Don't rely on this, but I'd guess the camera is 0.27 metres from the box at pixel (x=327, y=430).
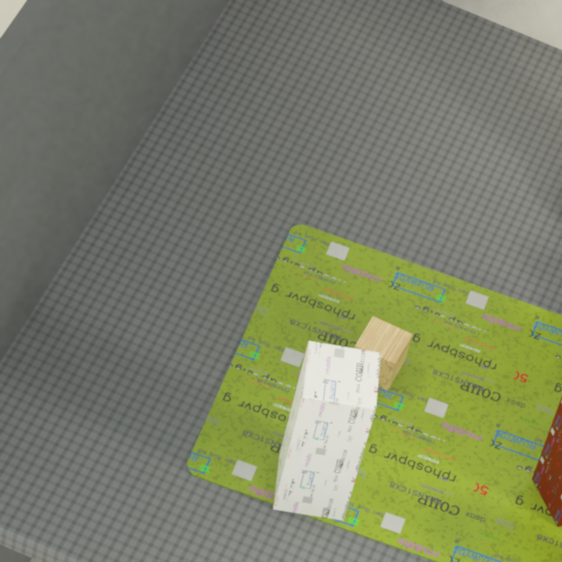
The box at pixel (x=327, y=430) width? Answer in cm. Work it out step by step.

Depth ≈ 311.2 cm
Edge pixels: (288, 421), (366, 441)
Size in pixels = √((366 − 288)² + (441 − 421)²) = 81 px
Focal length ≈ 3120 px
Actual size = depth × size in pixels / focal length = 311.2 × 81 / 3120 = 8.1 cm
